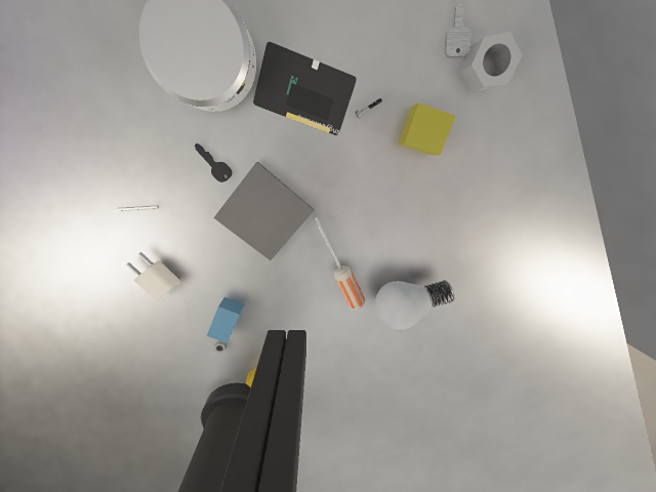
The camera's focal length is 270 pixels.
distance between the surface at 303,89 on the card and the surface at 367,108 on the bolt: 0.062 m
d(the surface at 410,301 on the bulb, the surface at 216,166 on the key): 0.238 m
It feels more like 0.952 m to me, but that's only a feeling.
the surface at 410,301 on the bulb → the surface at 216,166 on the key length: 0.238 m
